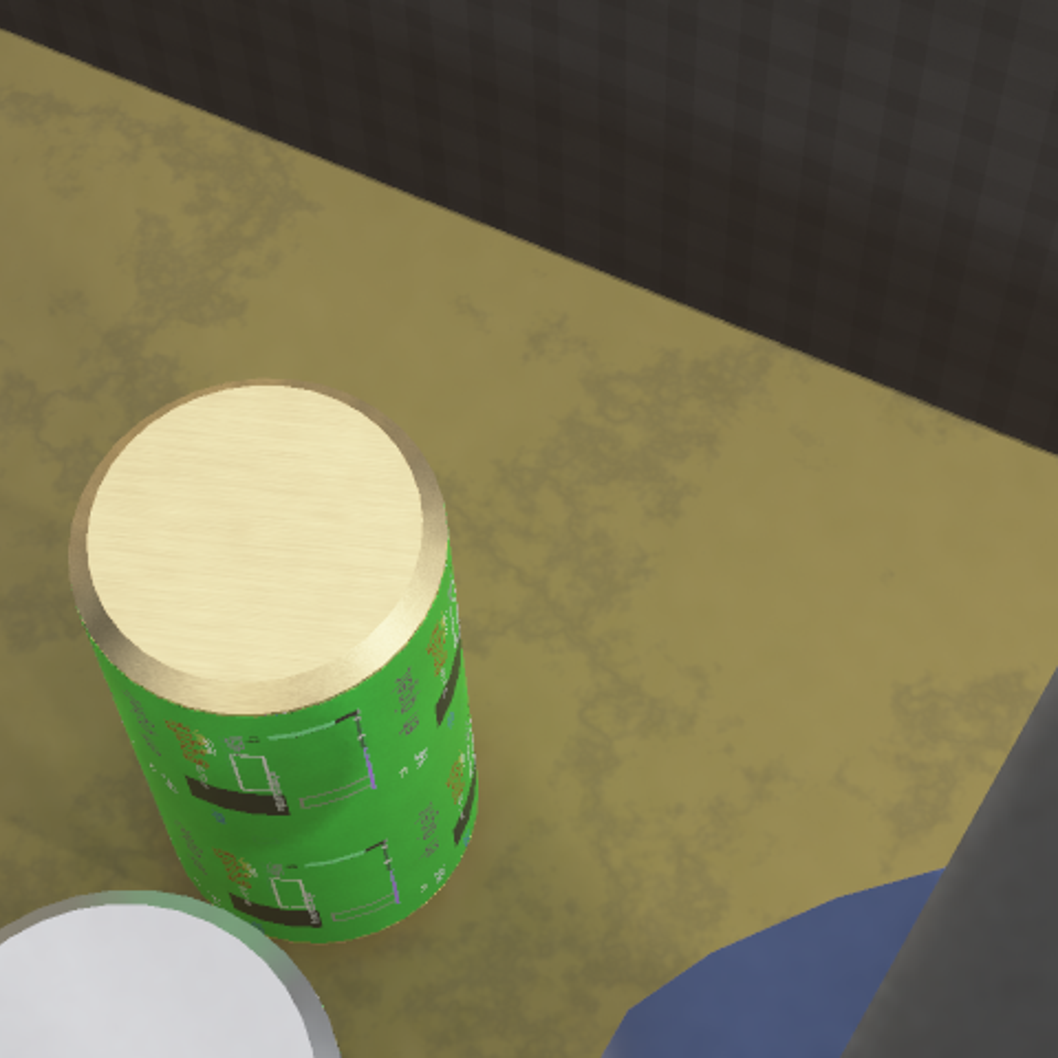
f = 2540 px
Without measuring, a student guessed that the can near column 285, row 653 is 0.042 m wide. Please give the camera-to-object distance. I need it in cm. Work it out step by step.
Real span ≈ 6.4 cm
Edges: (106, 683), (459, 641)
Span in pixels = √((459 - 106)² + (683 - 641)²) = 355 px
Depth = focal length · real span / span in pixels = 2540 · 6.4 / 355 = 45.8 cm
